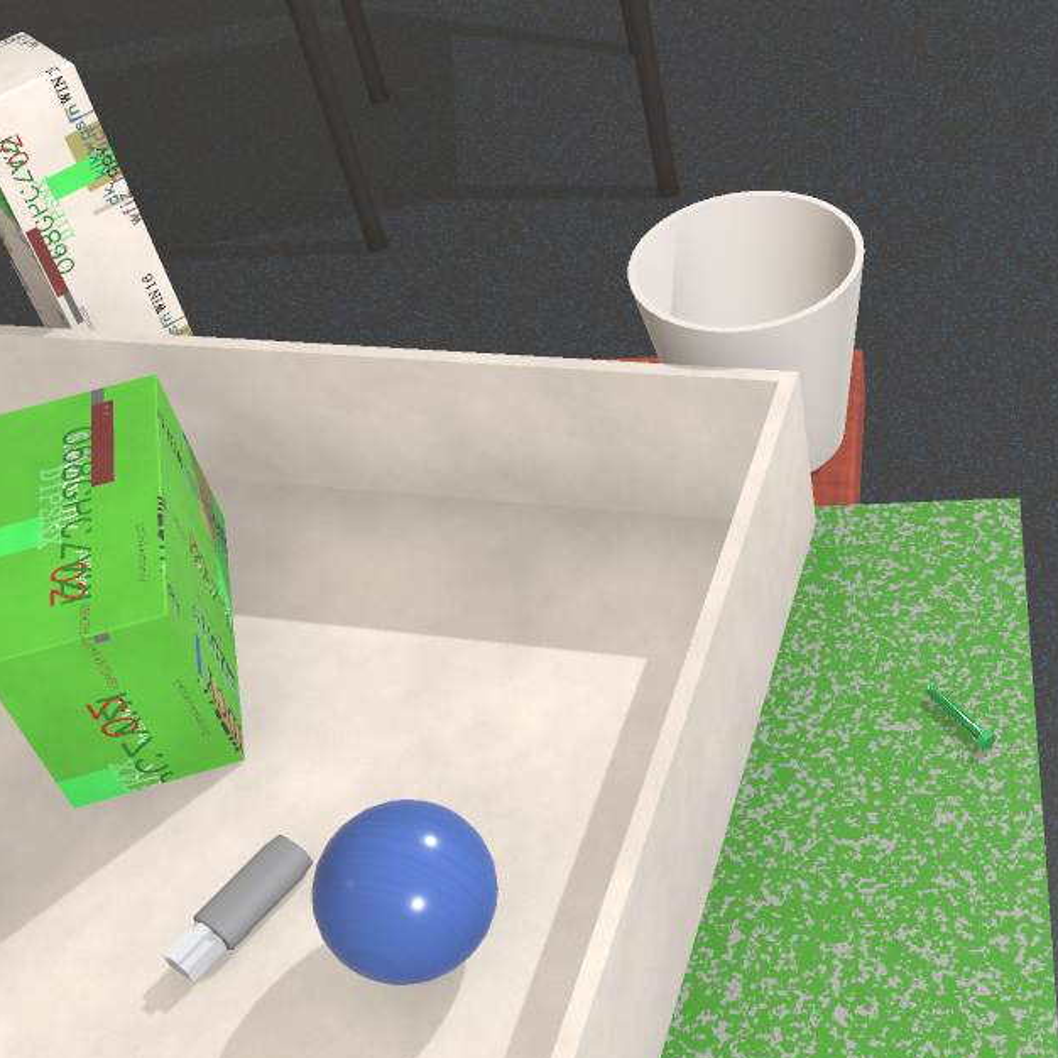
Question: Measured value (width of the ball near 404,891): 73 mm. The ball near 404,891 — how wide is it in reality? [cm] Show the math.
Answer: Physical span = 7.3 cm (your figure)
Answer: 7.3 cm
